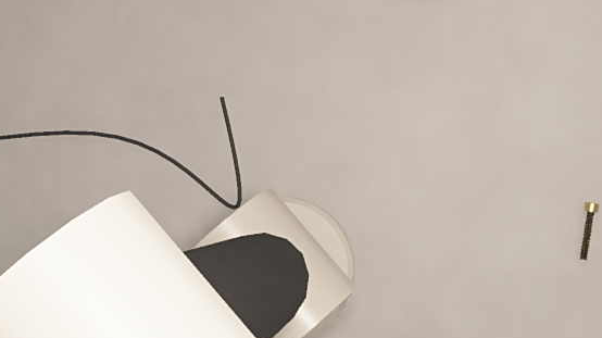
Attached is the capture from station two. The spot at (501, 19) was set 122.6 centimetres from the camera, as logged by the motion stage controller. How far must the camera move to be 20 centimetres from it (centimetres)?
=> 102.6 centimetres
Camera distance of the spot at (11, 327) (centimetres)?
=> about 56.1 centimetres
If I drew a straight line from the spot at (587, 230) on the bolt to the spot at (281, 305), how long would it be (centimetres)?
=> about 42.5 centimetres
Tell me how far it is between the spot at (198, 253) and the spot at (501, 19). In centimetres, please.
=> about 56 centimetres
